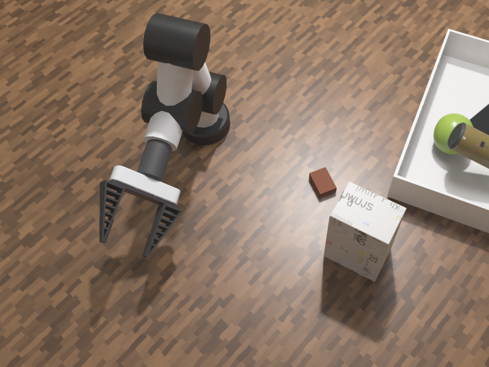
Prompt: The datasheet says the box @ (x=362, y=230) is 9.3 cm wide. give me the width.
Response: It's 9.3 cm, as stated.

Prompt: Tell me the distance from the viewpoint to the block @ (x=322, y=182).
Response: Depth: 101.5 cm.

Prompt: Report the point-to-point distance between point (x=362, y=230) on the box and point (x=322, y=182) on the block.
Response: Straight line: 20.3 cm.

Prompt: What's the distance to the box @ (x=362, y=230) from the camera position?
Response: 82.5 cm from the camera.

